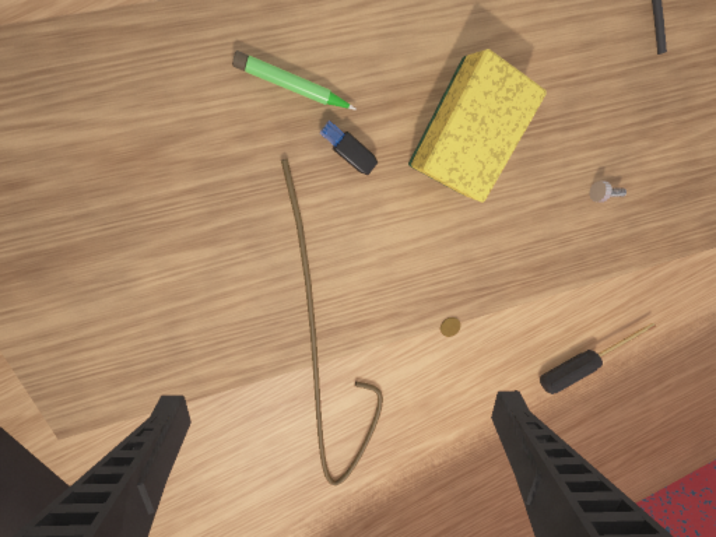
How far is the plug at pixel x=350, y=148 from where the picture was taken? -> The camera is 29.6 centimeters from the plug at pixel x=350, y=148.
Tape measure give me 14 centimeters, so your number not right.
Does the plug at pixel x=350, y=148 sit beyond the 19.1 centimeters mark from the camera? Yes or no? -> No.
